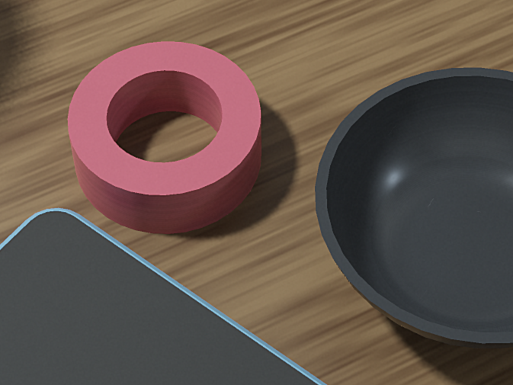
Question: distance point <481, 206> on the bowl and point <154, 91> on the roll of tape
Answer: 99 mm

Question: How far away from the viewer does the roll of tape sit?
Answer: 447 mm

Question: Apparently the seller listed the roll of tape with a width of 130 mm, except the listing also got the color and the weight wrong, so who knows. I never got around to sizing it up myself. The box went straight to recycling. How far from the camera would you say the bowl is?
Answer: 431 mm

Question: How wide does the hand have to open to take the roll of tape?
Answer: 52 mm

